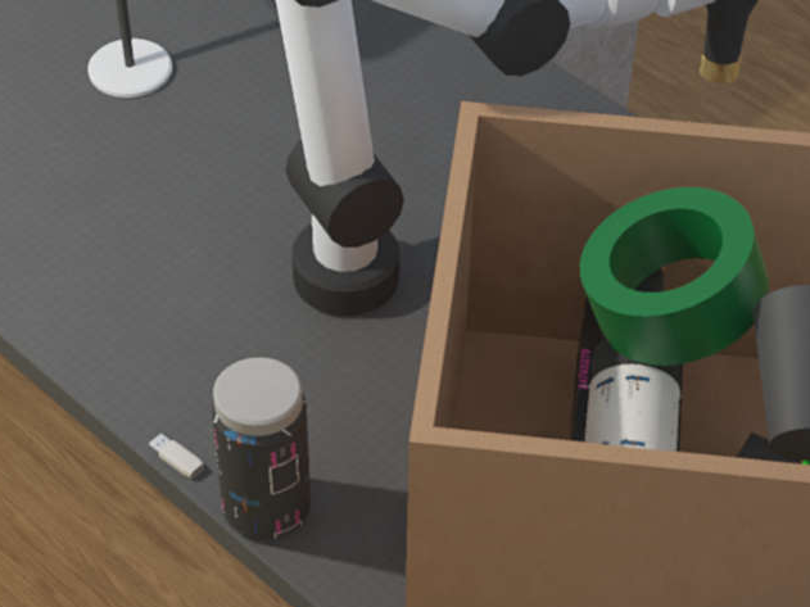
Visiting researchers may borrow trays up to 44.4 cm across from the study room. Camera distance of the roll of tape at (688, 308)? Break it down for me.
True size ~ 11.2 cm
Edge pixels: (591, 304), (759, 248)
Size in the image = sqrt((759 - 591)**2 + (304 - 248)**2) = 177 px
Focal length ~ 1870 px
Distance = focal length * true size / size in the image = 1870 * 11.2 / 177 = 118.3 cm
